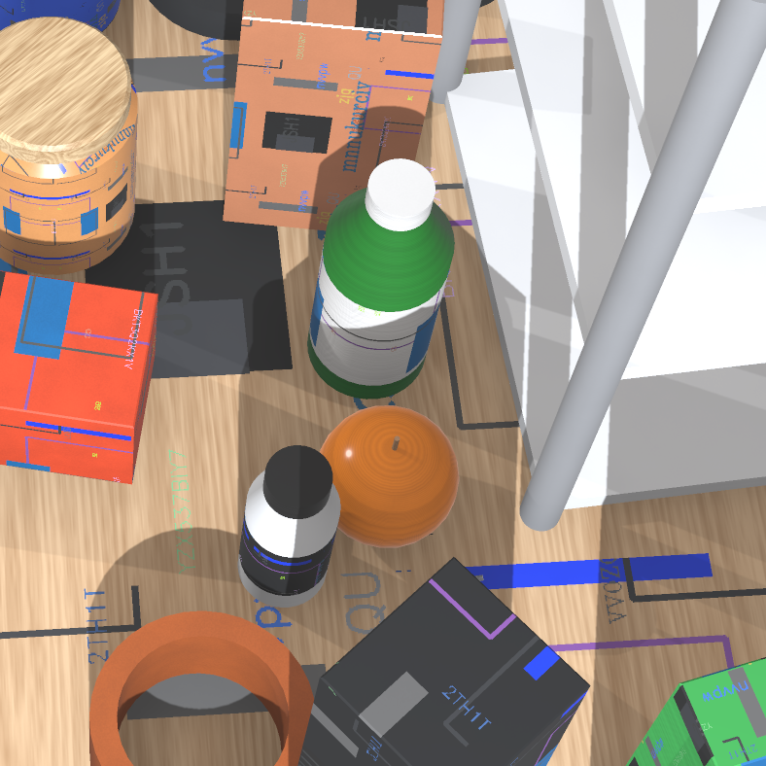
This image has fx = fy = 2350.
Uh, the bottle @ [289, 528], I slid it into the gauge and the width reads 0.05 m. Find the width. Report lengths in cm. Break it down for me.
Actual span = 5.0 cm (your figure)
So the width is 5.0 cm.
